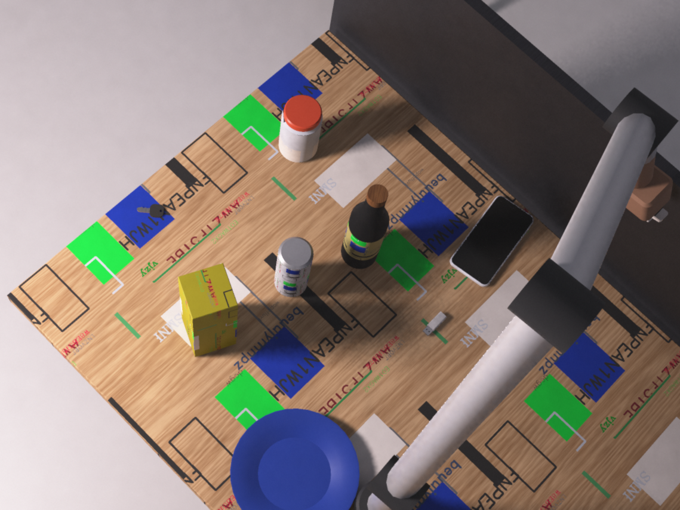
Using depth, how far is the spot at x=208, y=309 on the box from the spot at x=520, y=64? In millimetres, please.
~579 mm
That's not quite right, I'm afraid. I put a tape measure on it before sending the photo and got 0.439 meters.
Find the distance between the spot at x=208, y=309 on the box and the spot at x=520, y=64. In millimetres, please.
439 mm
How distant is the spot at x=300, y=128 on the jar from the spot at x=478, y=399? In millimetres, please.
~550 mm
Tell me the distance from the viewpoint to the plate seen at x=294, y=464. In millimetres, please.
~1278 mm
